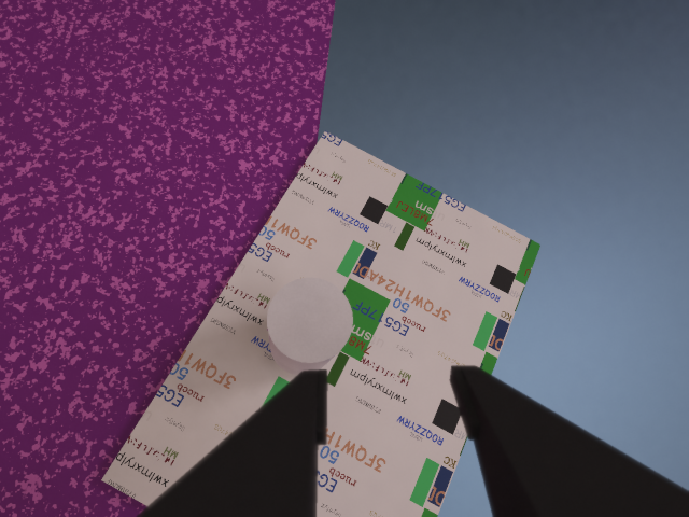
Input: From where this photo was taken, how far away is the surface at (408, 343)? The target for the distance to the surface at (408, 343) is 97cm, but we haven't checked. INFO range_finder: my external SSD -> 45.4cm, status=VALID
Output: Along the camera's viewing axis, the surface at (408, 343) is 26cm out.
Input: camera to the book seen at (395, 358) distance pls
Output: The distance from the camera to the book seen at (395, 358) is 25.6cm.
